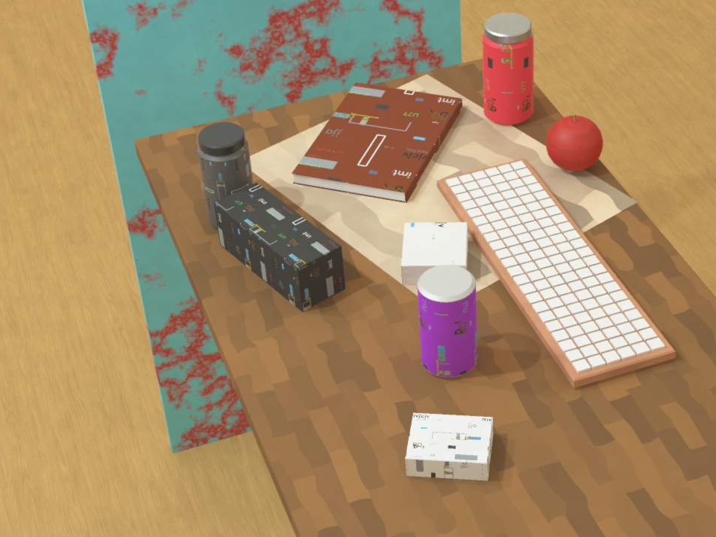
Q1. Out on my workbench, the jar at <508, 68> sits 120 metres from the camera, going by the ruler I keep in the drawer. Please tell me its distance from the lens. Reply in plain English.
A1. I think there's been a mix-up: it looks like 2.14 metres, not 120 metres.

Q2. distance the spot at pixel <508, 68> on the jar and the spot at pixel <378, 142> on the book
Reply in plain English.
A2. About 0.21 metres, straight-line.

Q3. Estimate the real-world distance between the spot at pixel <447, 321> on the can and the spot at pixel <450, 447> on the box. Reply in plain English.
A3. Estimated: 0.15 metres.

